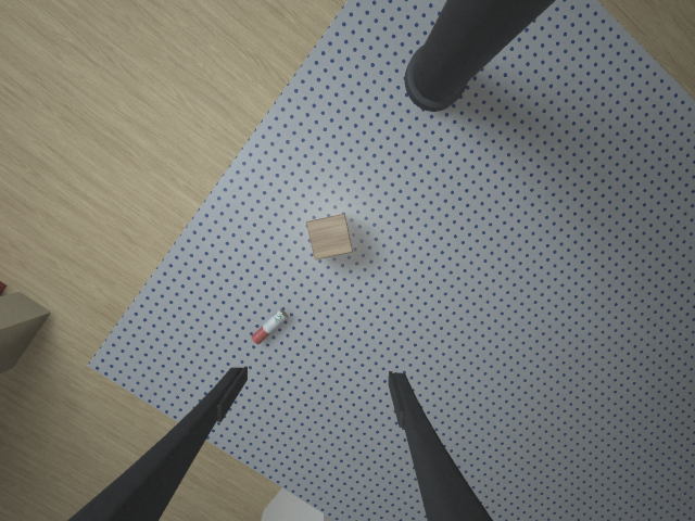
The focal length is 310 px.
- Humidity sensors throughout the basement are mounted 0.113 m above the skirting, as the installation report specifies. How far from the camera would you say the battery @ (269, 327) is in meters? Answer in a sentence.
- Relative to the camera, the battery @ (269, 327) sits at a depth of 0.483 m.
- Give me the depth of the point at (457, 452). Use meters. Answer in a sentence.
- The distance between the lens and the point at (457, 452) is 0.551 m.
